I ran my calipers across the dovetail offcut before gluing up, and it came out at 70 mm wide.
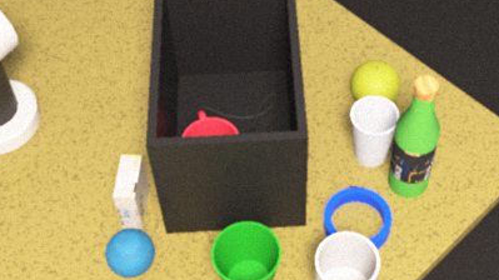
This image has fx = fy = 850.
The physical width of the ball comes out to 64 mm.
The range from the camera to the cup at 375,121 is 1271 mm.
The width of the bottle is 55 mm.
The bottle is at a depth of 1134 mm.
